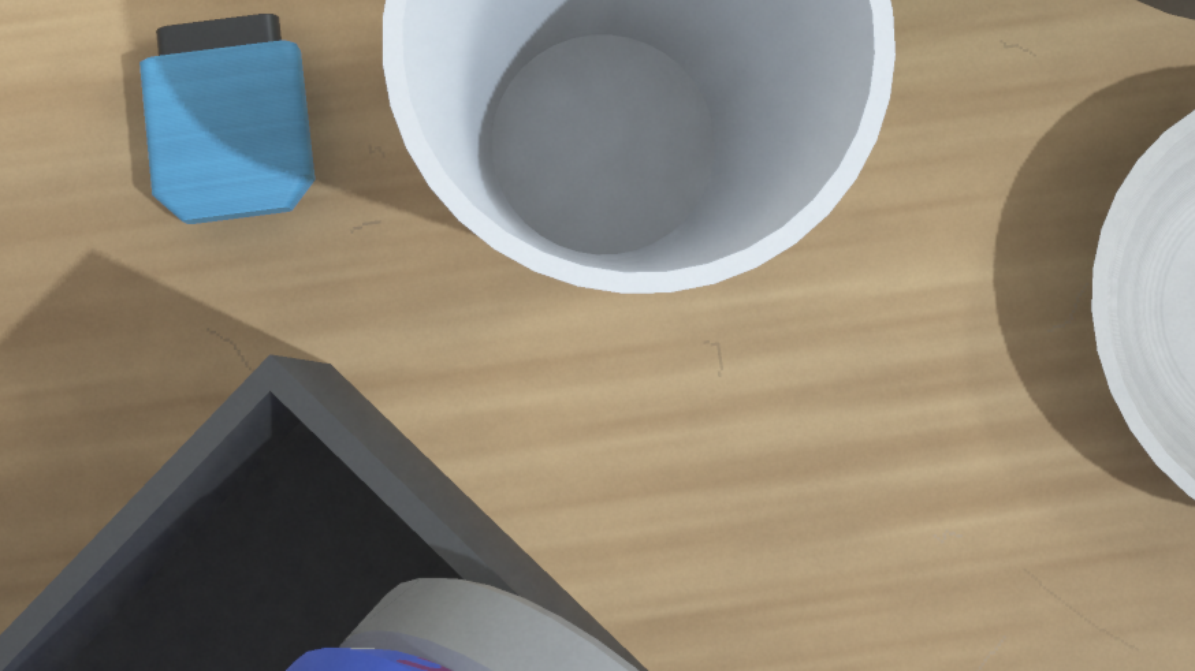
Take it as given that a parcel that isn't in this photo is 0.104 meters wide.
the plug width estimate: 0.033 meters
